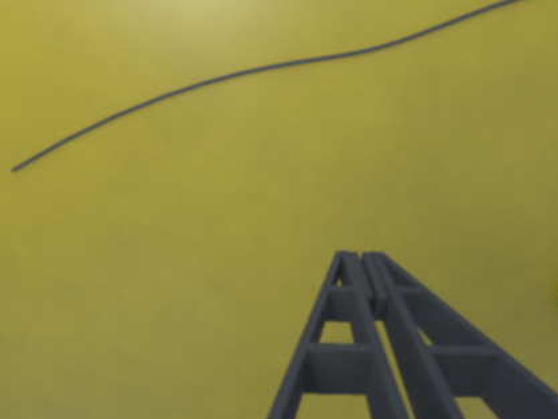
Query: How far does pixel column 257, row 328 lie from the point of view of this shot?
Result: Pixel column 257, row 328 sits about 426 mm away.
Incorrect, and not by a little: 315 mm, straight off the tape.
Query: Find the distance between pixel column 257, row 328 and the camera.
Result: It's 315 mm away.
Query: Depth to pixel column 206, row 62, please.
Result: The depth is 226 mm.
